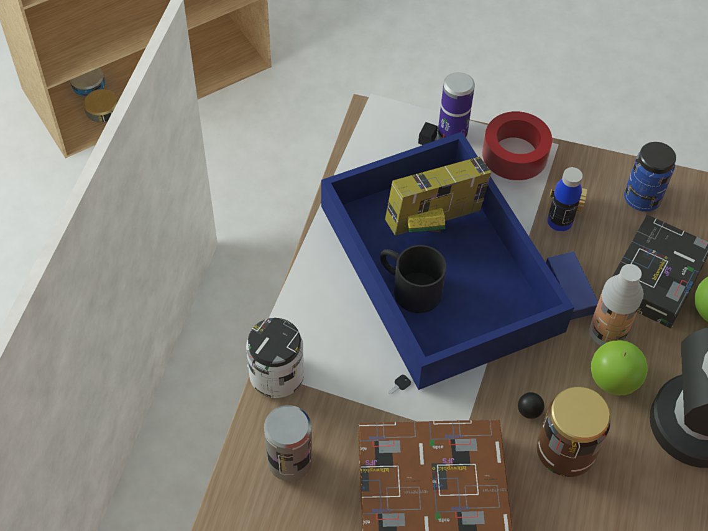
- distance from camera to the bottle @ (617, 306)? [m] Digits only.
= 1.75
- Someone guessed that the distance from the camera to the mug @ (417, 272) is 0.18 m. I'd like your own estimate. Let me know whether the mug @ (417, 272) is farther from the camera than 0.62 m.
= yes
